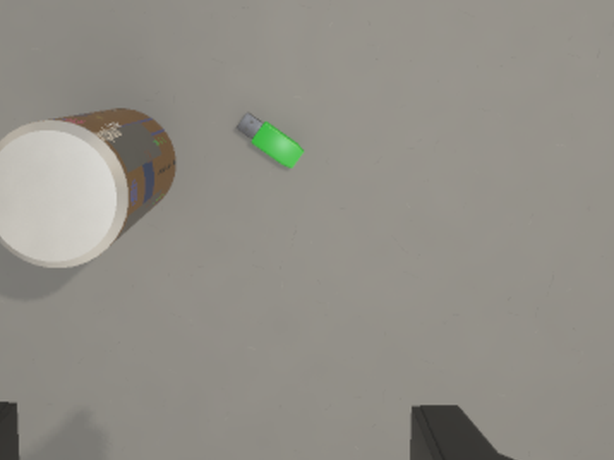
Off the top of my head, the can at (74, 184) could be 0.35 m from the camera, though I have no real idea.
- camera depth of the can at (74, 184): 0.28 m.
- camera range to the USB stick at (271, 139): 0.39 m.
